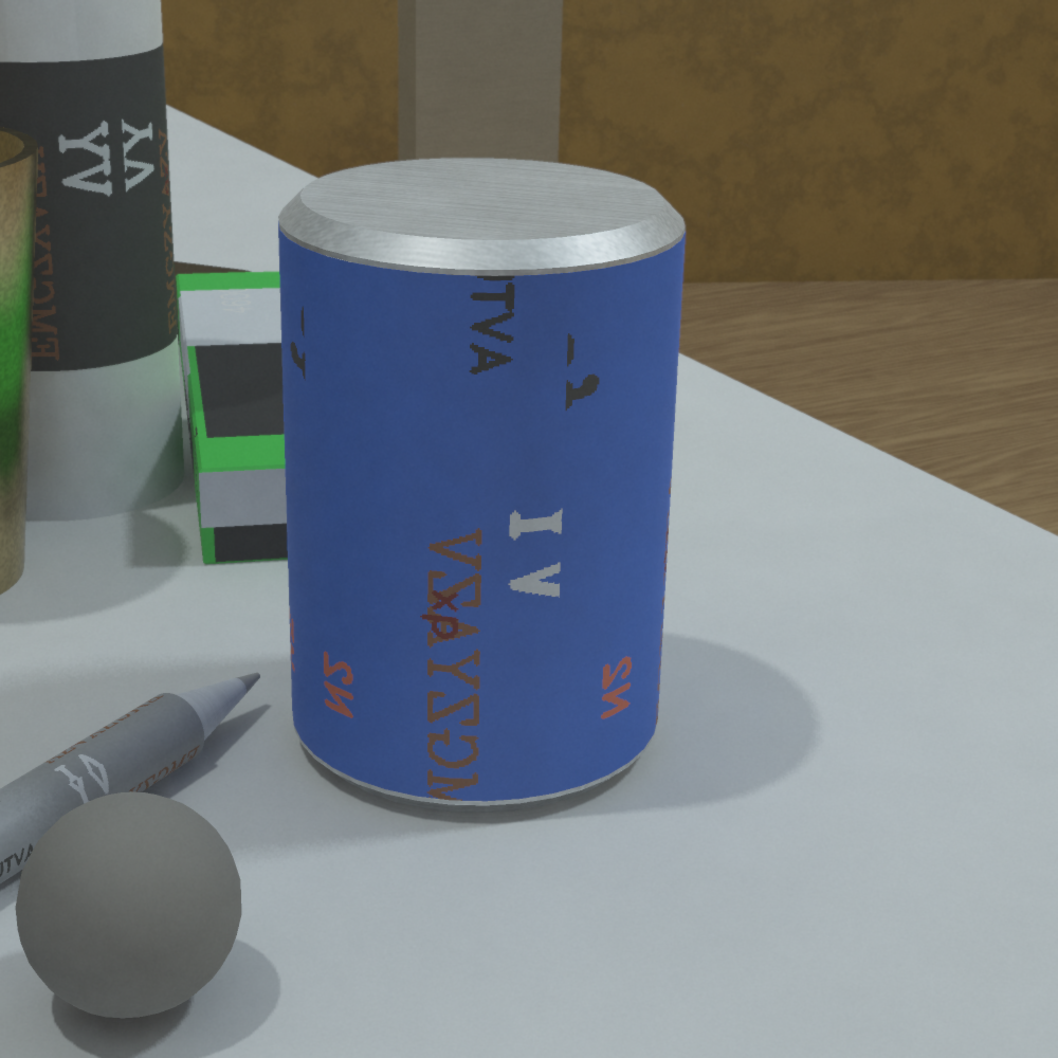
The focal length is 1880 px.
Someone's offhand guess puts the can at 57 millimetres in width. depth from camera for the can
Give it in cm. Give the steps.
True size: about 7.1 cm
Endpoints: (286, 485), (670, 485)
Apparent size = 670 - 286 = 384 px
Depth = focal length * true size / apparent size = 1880 * 7.1 / 384 = 34.8 cm
